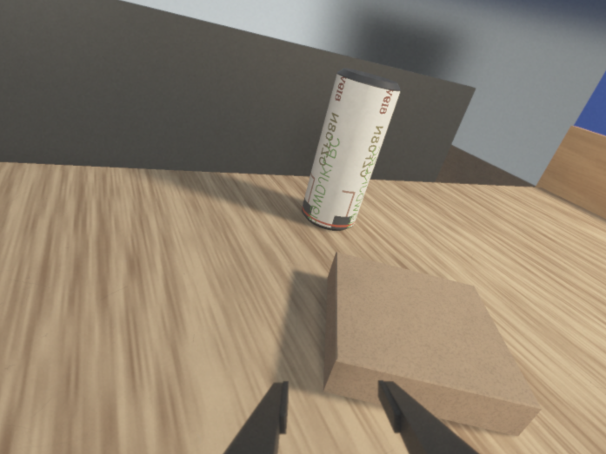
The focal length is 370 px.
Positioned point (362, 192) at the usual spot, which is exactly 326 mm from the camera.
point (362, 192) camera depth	326 mm
